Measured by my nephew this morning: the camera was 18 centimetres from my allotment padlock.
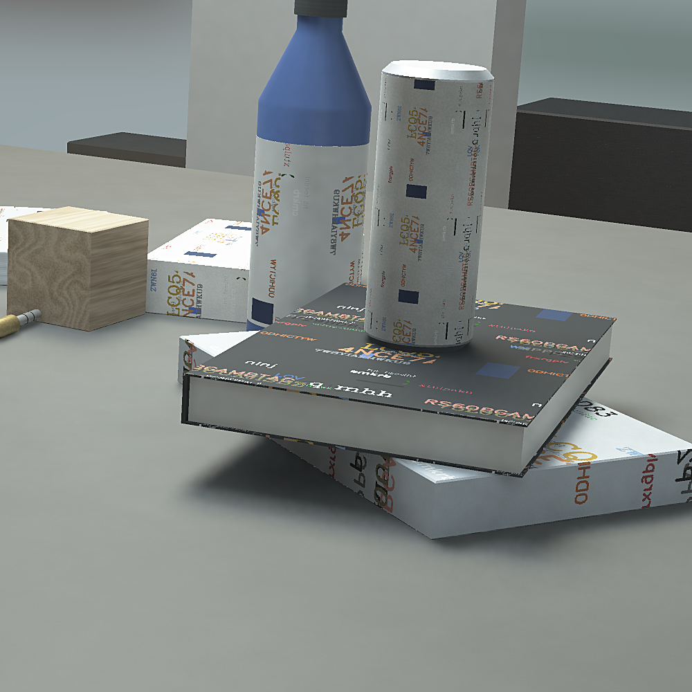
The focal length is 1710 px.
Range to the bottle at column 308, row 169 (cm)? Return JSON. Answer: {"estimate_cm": 96.1}
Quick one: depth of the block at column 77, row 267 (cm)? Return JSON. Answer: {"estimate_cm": 101}
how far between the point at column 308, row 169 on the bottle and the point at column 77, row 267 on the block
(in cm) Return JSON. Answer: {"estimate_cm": 15.5}
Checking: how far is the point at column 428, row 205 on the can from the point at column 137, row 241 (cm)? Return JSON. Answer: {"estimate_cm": 30}
